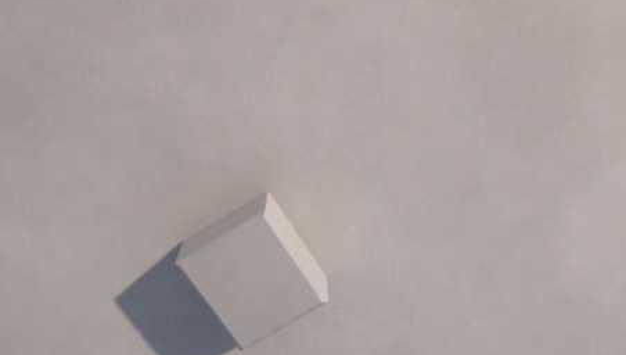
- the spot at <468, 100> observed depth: 27.1 cm
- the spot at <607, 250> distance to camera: 28.6 cm
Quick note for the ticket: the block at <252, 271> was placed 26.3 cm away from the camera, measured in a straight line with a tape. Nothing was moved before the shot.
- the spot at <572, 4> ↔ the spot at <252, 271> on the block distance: 12.8 cm
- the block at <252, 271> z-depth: 26.3 cm
